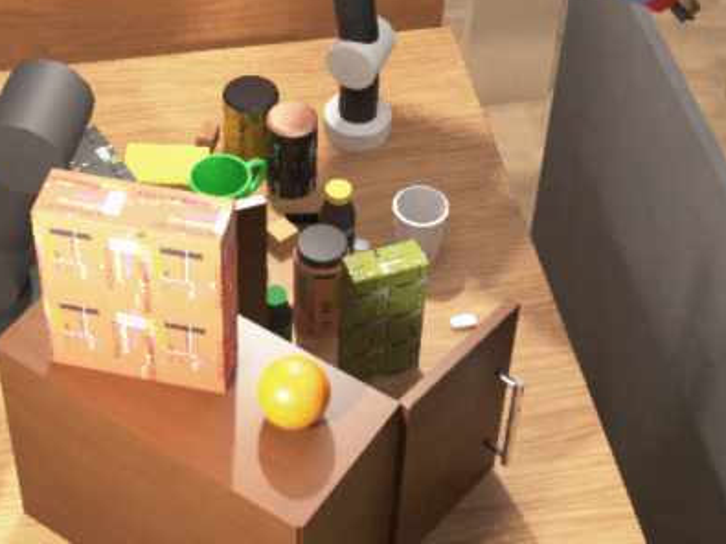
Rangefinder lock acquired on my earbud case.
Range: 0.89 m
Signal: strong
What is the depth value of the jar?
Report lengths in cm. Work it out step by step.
Real size ≈ 5.5 cm
Opposite edges: (293, 278), (339, 281)
Apparent size = sqrt((339 - 293)^2 + (281 - 278)^2) = 46 px
Focal length ≈ 1600 px
Distance from the camera = focal length * real size / apparent size = 1600 * 5.5 / 46 = 191.3 cm
